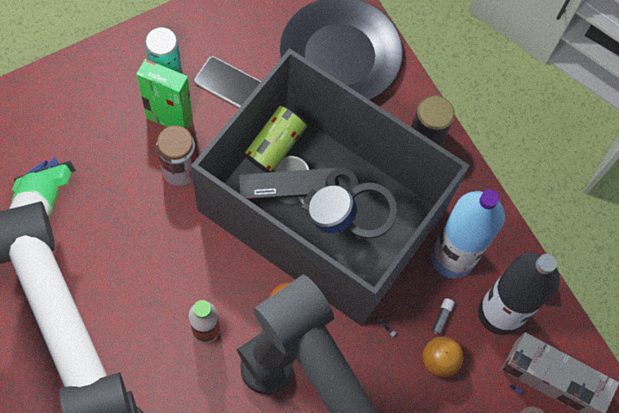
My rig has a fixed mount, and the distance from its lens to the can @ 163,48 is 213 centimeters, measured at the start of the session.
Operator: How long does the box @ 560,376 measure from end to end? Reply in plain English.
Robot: 22 centimeters.
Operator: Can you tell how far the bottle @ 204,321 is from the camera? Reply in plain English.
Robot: That's 192 centimeters.
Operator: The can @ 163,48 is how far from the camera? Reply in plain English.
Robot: Using the given value, 213 centimeters.
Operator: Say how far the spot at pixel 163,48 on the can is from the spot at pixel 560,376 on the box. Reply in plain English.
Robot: It comes to 110 centimeters.
